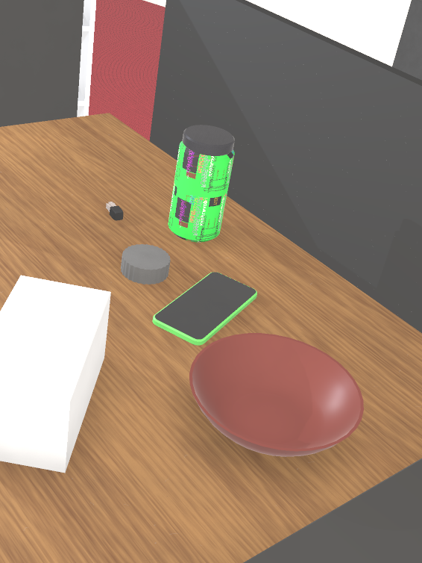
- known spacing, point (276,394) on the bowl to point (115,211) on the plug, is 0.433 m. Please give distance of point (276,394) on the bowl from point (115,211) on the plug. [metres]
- 0.433 m
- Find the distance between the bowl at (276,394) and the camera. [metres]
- 0.903 m
